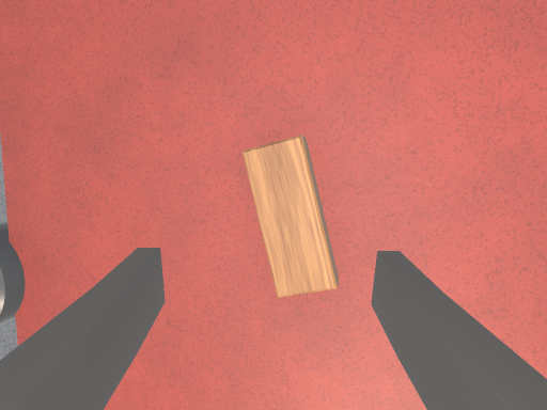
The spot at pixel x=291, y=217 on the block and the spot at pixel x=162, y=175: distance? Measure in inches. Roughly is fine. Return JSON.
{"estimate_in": 4}
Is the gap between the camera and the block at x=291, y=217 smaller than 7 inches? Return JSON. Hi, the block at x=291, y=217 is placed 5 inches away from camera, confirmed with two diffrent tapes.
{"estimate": true}
